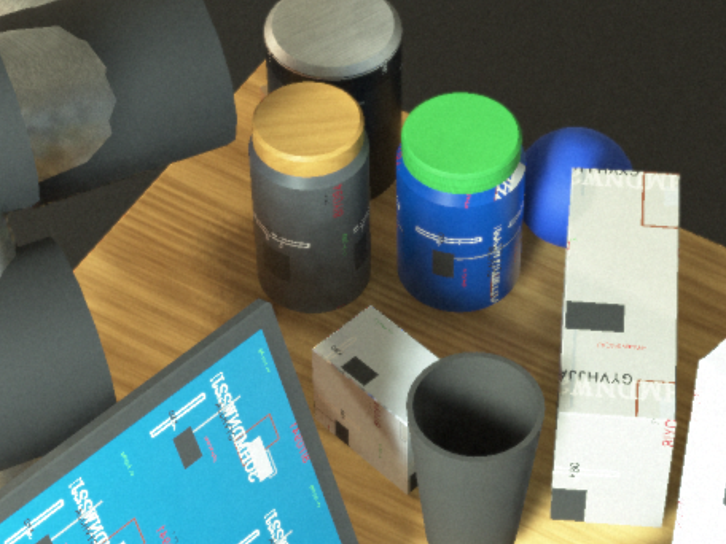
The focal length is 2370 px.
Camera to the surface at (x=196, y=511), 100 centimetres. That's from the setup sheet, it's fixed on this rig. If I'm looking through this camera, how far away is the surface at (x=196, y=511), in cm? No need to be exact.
100
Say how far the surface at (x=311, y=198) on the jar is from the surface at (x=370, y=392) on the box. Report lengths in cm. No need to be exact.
10
